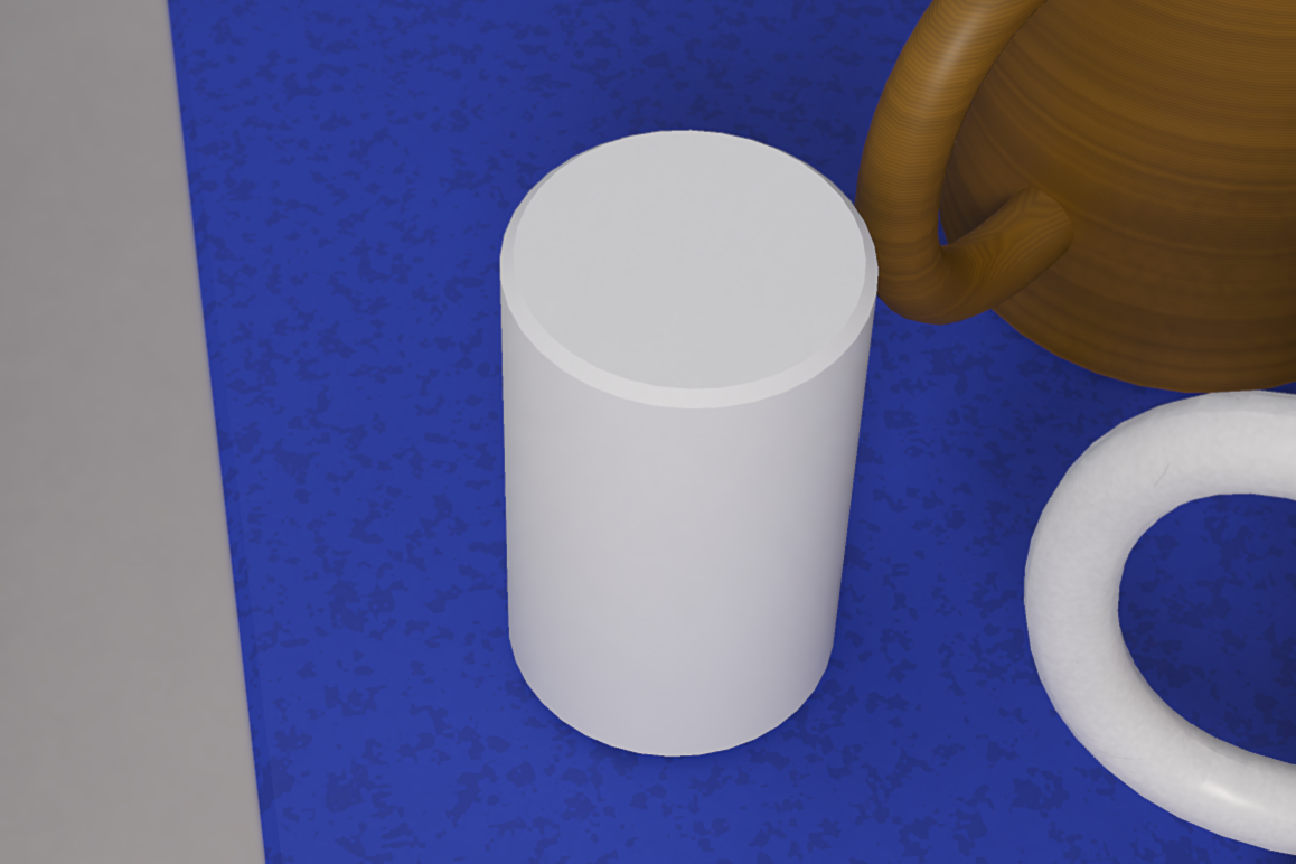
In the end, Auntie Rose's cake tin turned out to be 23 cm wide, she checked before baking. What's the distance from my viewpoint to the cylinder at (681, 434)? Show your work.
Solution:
Actual size ≈ 3.9 cm
Edges: (505, 443), (857, 443)
Size in the image = 857 − 505 = 352 px
Focal length ≈ 2910 px
Depth = focal length × actual size ÷ size in the image = 2910 × 3.9 ÷ 352 = 32.2 cm
